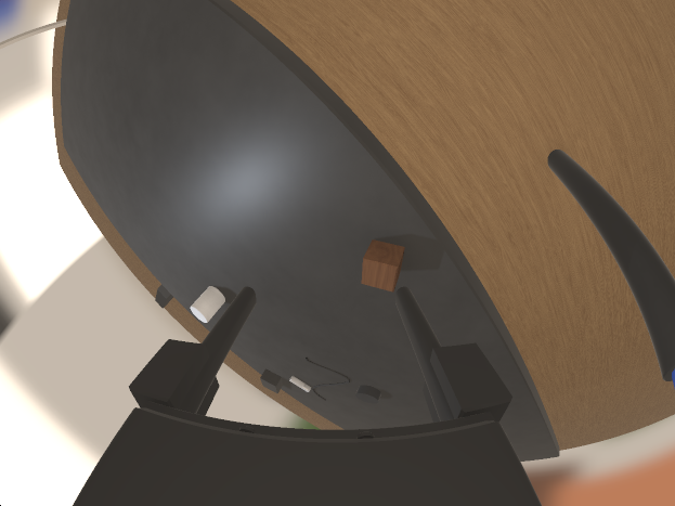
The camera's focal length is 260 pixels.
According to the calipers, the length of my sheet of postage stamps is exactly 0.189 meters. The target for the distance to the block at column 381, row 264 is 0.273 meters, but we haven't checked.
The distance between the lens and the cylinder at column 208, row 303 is 0.388 meters.
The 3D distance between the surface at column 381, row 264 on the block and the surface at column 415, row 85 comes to 0.854 meters.
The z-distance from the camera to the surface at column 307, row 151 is 0.197 meters.
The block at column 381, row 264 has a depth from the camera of 0.2 meters.
